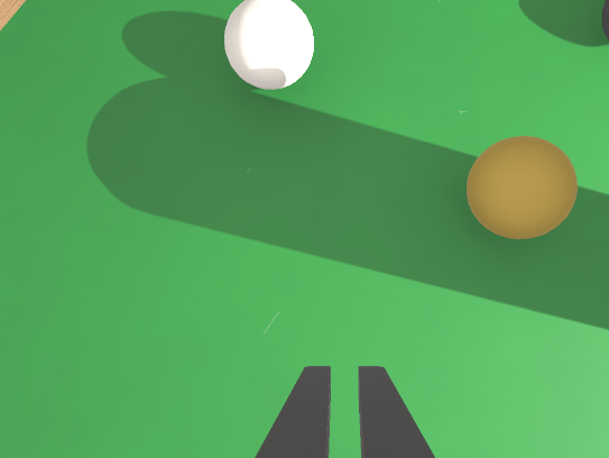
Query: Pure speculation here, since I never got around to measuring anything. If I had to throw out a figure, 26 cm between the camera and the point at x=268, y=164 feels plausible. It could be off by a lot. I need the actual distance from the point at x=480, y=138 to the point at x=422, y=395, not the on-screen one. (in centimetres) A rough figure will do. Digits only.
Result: 11
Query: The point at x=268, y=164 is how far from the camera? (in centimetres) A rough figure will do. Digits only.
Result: 22
